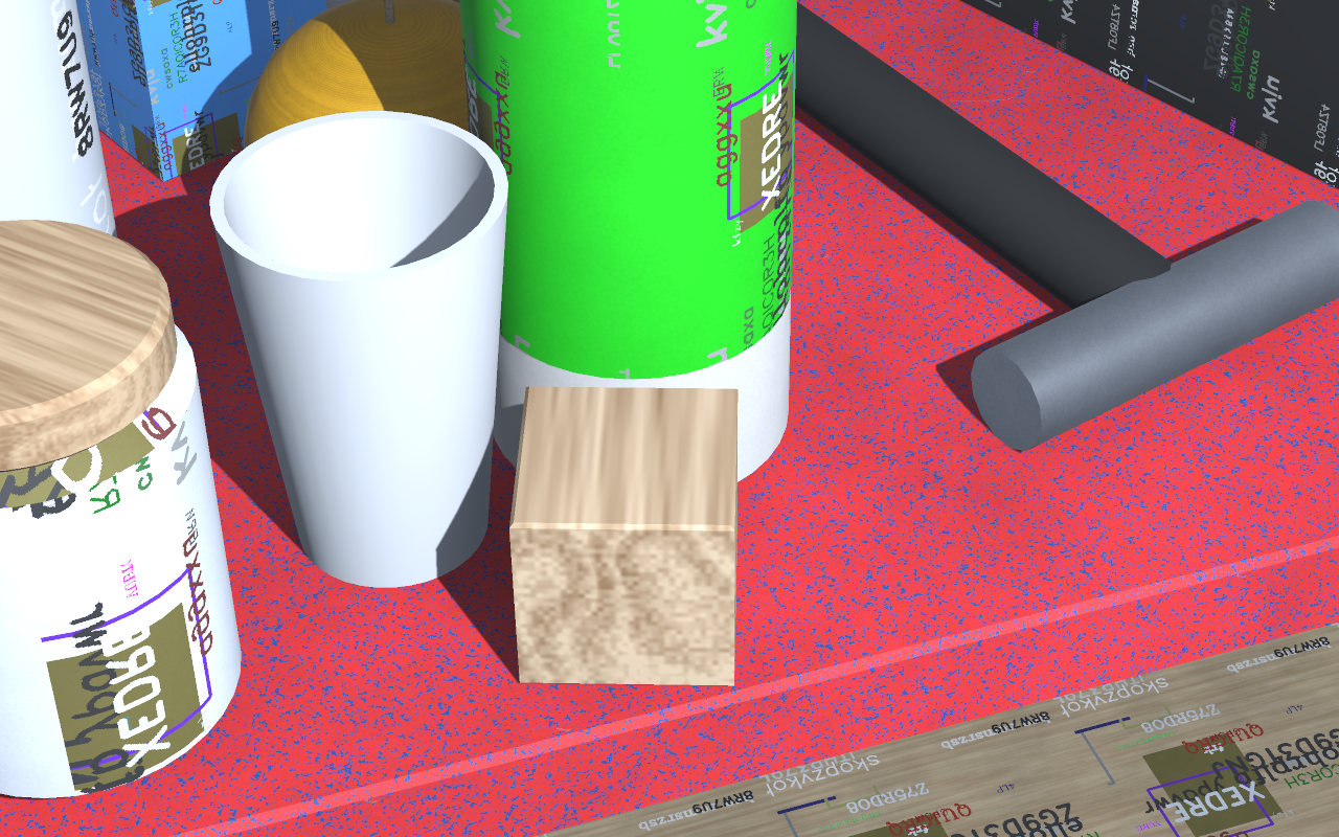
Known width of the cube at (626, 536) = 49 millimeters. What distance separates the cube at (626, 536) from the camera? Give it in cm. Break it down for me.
Physical span ≈ 4.9 cm (from the question)
Opposite edges: (509, 534), (736, 537)
Span in pixels = √((736 − 509)² + (537 − 534)²) = 227 px
Focal length ≈ 2710 px
Distance = focal length × physical span ÷ span in pixels = 2710 × 4.9 ÷ 227 = 58.5 cm
